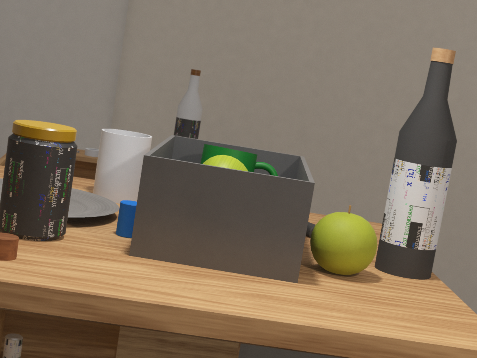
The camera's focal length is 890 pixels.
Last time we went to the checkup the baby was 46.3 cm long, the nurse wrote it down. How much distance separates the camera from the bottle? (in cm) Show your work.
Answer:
Actual size ≈ 7.5 cm
Opposite edges: (394, 157), (451, 168)
Apparent size = √((451 − 394)² + (168 − 157)²) = 58 px
Distance from the camera = focal length × actual size ÷ apparent size = 890 × 7.5 ÷ 58 = 115.1 cm
